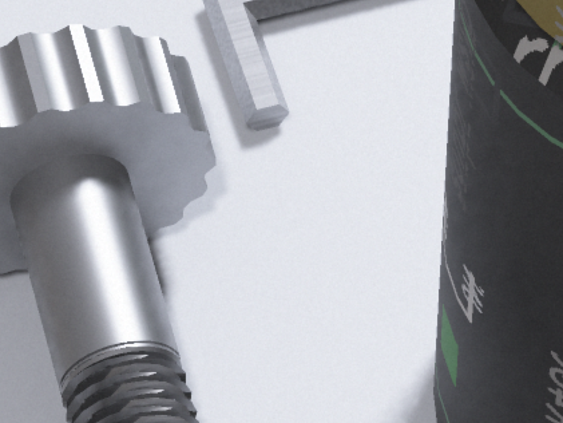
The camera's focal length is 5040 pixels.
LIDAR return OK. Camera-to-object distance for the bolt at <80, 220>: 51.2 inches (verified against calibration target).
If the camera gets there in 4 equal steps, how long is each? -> 12.8 inches
